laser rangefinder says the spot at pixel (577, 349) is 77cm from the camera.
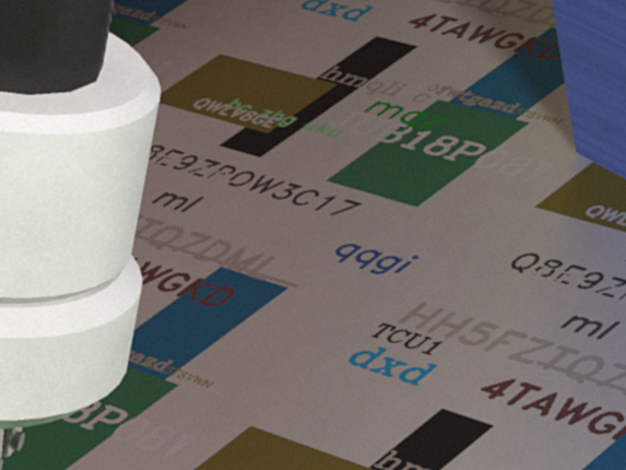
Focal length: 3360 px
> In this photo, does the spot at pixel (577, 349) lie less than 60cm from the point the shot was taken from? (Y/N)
N.
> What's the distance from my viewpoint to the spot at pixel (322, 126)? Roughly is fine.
88cm.
